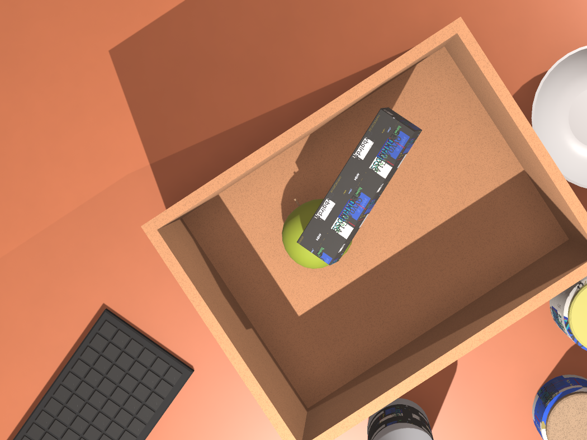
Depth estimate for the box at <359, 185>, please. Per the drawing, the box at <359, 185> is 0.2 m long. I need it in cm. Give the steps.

True size ≈ 20.0 cm (given)
Opposite edges: (315, 254), (402, 116)
Size in the image = sqrt((402 - 315)^2 + (254 - 116)^2) = 163 px
Focal length ≈ 1440 px
Depth = focal length * true size / size in the image = 1440 * 20.0 / 163 = 176.7 cm
